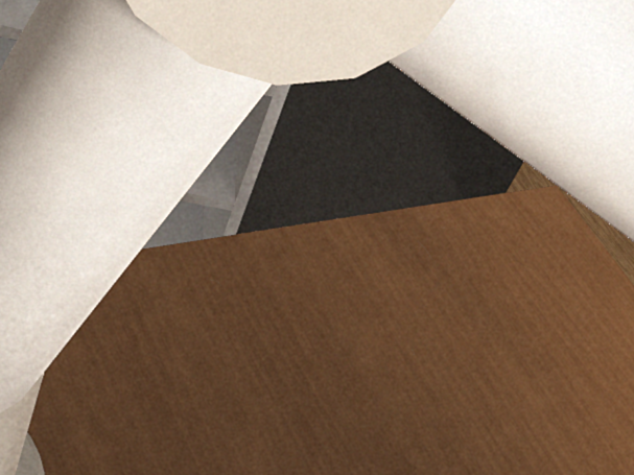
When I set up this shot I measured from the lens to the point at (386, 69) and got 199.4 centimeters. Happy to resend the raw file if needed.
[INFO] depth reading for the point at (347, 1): 27.6 centimeters
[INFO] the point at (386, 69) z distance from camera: 199.4 centimeters
